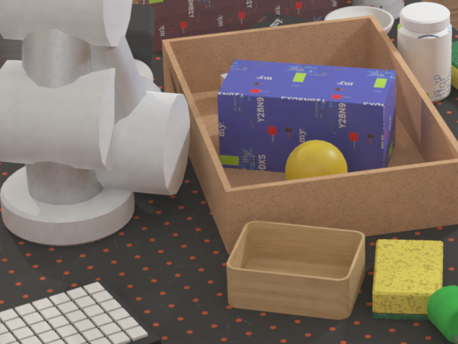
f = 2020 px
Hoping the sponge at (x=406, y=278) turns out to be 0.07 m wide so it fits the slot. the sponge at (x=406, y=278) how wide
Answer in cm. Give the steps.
Distance from the camera ≈ 198.9 cm
Opposite edges: (373, 278), (441, 280)
Size in the image = √((441 − 373)² + (280 − 278)²) = 68 px
Actual size = distance from the camera × size in the image ÷ focal length = 198.9 × 68 ÷ 2020 = 6.7 cm
